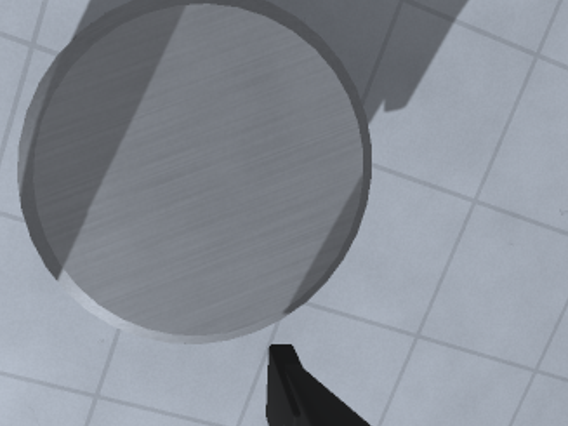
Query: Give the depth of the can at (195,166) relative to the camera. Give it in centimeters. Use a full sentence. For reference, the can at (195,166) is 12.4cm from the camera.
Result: The depth of the can at (195,166) is 12.4cm.
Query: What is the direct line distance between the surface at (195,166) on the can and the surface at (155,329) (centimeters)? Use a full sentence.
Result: In the real scene, the surface at (195,166) on the can and the surface at (155,329) are separated by 3.7cm, point to point.
